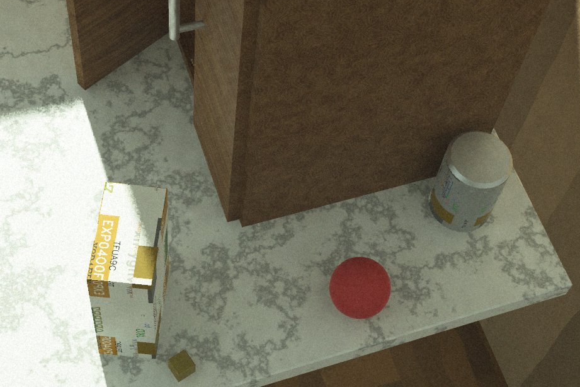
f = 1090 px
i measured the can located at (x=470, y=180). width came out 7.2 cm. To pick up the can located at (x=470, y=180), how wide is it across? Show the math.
True size = 7.2 cm (given)
No estimate is needed, so the answer is 7.2 cm.
